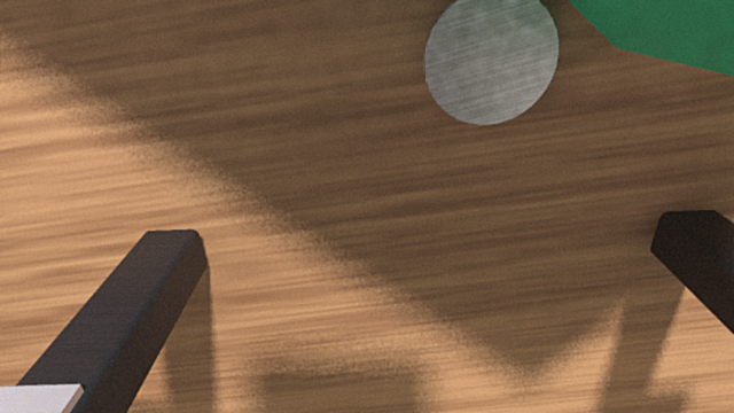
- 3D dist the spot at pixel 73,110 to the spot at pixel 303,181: 4.5 centimetres
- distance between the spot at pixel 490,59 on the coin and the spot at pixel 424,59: 1.1 centimetres
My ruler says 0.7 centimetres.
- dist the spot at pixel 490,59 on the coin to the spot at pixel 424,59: 0.7 centimetres
